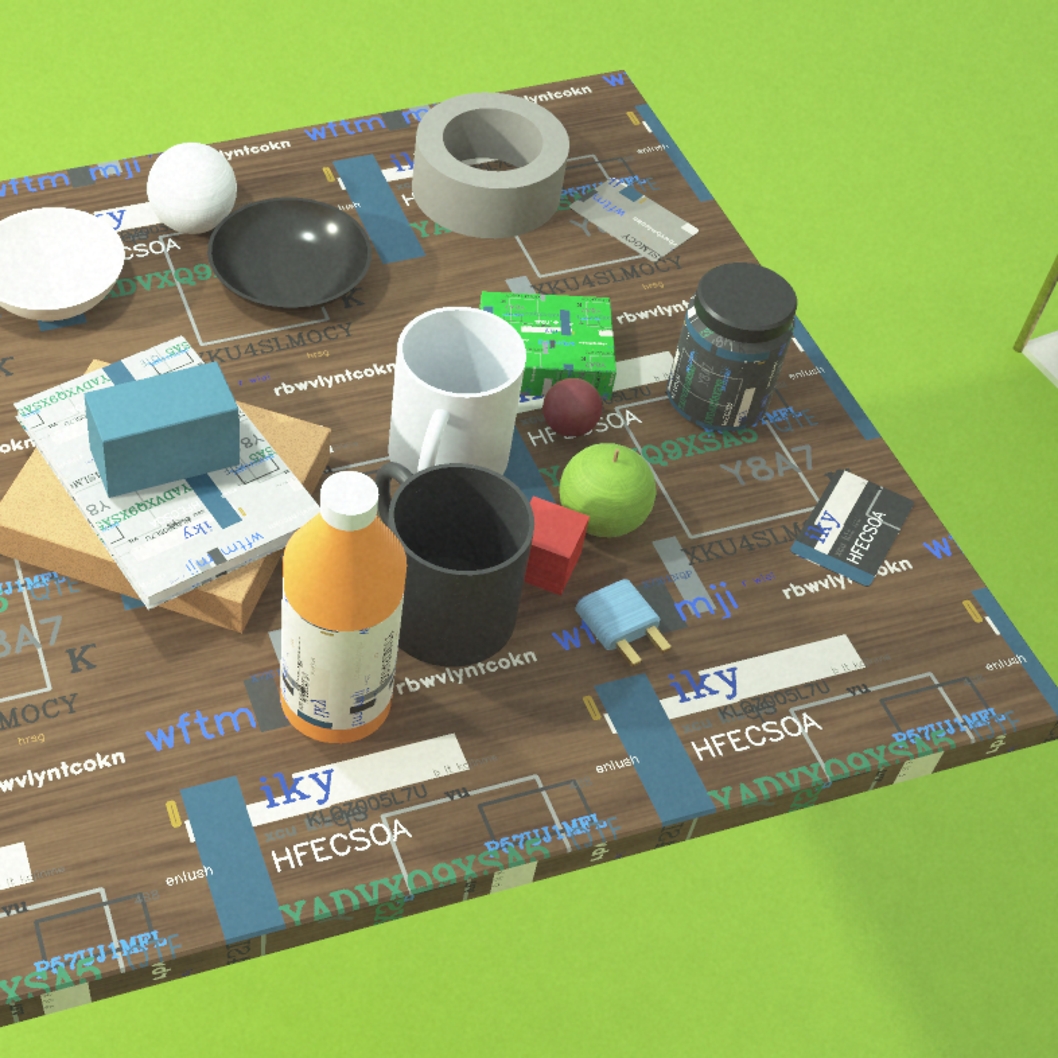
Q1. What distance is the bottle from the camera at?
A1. about 919 mm

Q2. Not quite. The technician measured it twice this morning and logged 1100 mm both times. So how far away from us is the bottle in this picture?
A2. 1100 mm

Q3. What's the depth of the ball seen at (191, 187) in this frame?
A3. about 1499 mm

